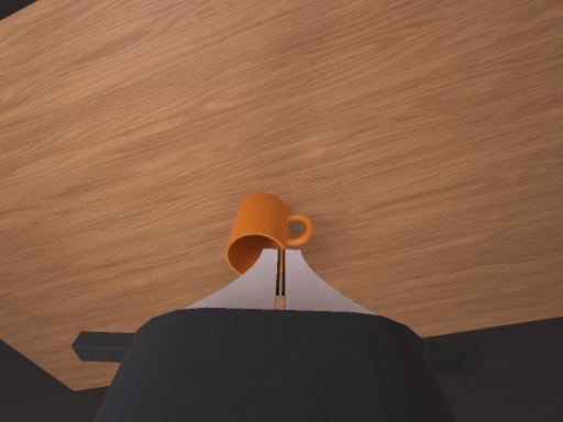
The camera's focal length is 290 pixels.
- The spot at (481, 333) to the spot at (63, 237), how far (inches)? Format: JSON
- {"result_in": 84.3}
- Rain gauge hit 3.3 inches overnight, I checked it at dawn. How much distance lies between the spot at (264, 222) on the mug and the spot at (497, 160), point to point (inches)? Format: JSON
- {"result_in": 12.8}
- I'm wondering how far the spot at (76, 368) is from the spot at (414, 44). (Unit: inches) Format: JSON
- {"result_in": 38.8}
